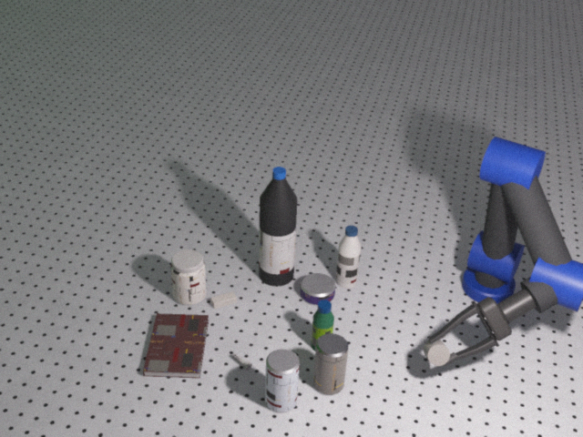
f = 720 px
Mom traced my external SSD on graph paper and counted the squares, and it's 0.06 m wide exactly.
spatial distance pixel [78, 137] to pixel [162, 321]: 0.93 m
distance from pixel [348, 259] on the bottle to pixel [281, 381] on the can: 0.41 m
